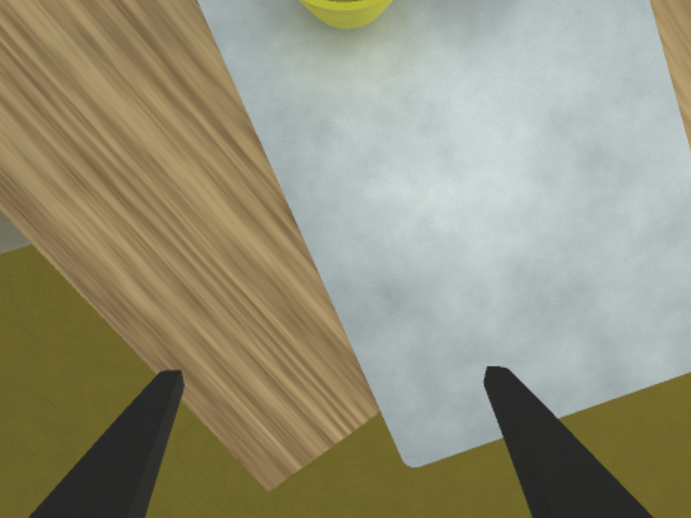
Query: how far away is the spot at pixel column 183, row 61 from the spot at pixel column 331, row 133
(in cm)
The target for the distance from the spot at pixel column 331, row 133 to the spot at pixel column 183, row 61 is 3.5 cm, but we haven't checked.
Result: 9.4
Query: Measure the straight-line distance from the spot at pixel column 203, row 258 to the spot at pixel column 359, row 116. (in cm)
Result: 12.9
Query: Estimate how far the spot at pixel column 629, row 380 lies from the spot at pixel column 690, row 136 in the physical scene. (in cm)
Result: 15.4
